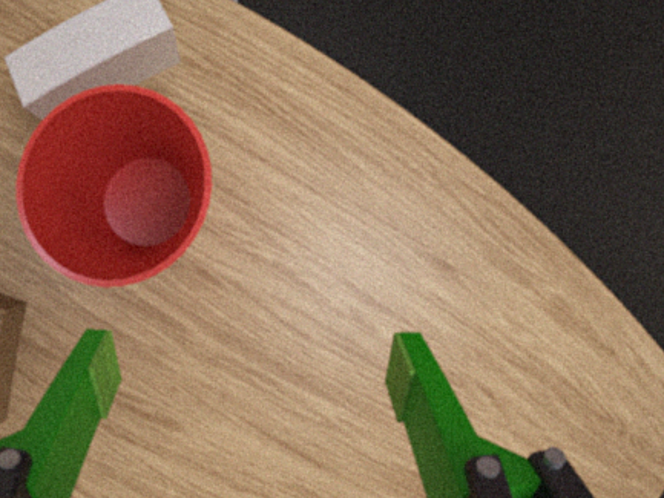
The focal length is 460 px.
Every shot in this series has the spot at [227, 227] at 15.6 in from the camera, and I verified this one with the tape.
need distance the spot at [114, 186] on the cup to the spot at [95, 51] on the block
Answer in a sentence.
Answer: I get 4.8 in.
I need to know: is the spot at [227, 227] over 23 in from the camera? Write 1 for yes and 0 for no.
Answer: 0
